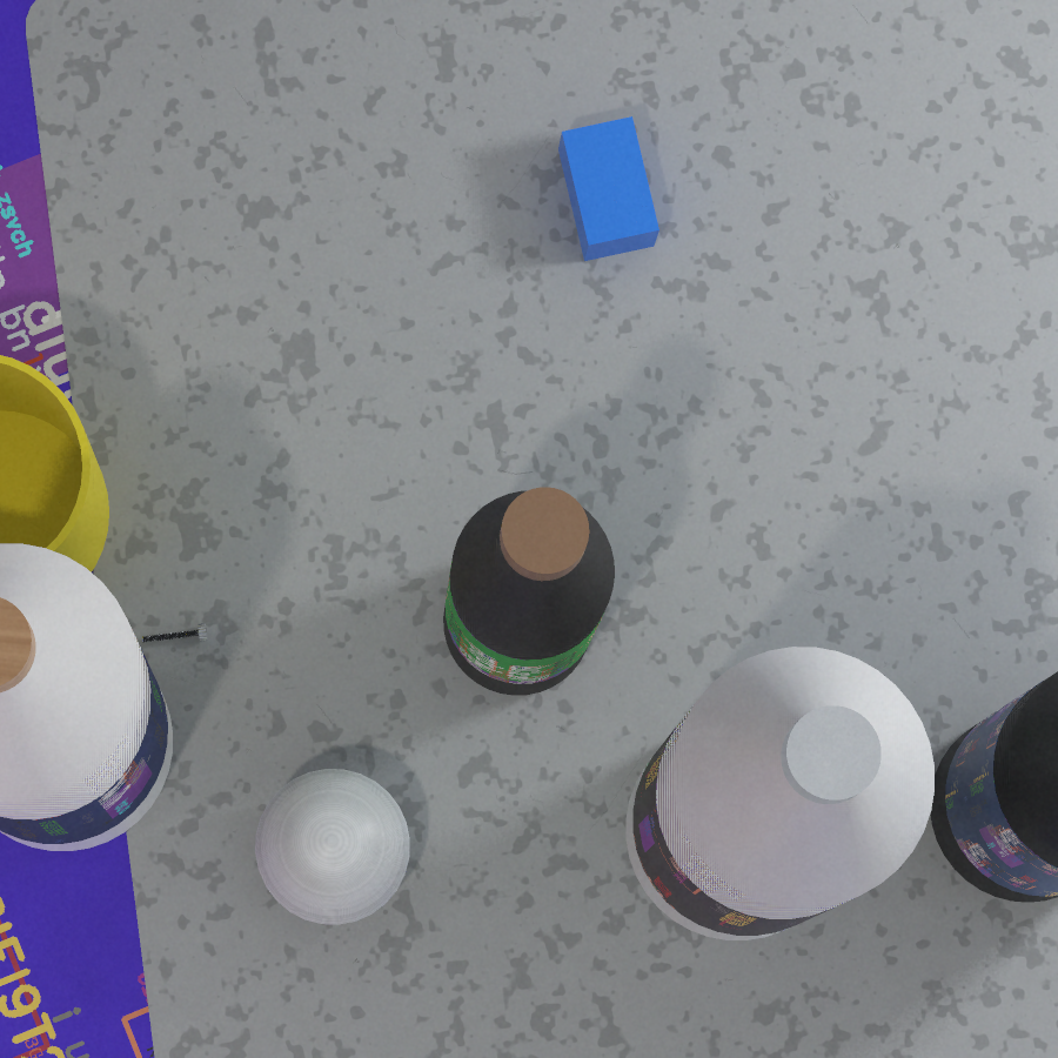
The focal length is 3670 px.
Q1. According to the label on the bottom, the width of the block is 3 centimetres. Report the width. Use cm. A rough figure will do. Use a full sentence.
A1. The span of the block from edge to edge is 3 centimetres.

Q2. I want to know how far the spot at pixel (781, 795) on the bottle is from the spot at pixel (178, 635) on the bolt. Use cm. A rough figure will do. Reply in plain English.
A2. Straight-line distance, the spot at pixel (781, 795) on the bottle to the spot at pixel (178, 635) on the bolt: 34 centimetres.

